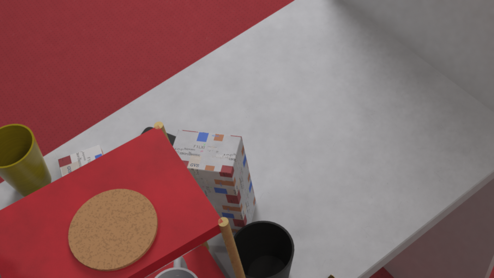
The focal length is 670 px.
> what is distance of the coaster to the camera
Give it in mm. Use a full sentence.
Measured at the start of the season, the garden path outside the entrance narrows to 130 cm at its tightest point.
In camera coordinates, the coaster has a depth of 697 mm.
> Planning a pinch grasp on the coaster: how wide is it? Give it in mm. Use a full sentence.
The coaster measures 95 mm across.
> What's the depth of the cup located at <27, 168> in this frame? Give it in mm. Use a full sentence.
In camera coordinates, the cup located at <27, 168> has a depth of 1059 mm.
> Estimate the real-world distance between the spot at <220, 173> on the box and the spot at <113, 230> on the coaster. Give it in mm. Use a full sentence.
A string stretched from the spot at <220, 173> on the box to the spot at <113, 230> on the coaster would measure 229 mm.
